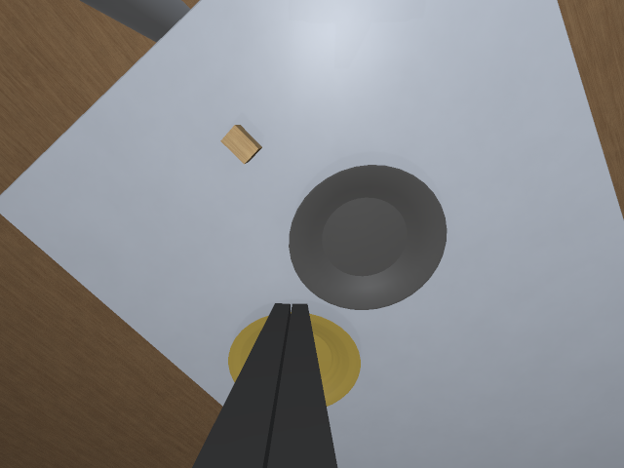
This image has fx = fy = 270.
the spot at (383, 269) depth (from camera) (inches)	14.6
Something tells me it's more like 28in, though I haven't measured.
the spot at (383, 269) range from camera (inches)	14.6
